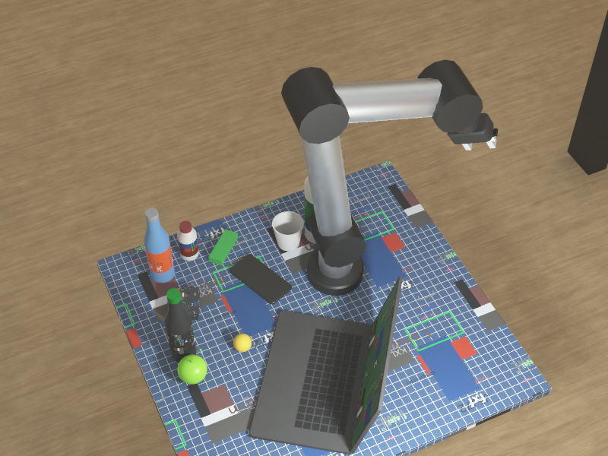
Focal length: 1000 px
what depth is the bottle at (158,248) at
~2.36 meters

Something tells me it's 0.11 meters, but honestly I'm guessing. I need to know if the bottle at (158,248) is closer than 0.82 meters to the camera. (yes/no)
No

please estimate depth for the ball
~2.3 meters

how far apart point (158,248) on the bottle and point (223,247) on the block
~0.21 meters

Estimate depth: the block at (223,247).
~2.51 meters

